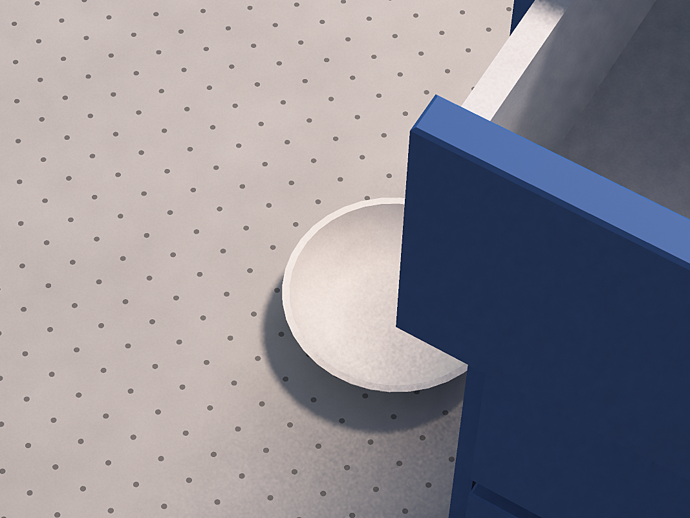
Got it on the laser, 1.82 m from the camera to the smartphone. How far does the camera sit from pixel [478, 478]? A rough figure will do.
Around 0.84 m.
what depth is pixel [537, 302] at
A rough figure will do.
Looks like 0.58 m.
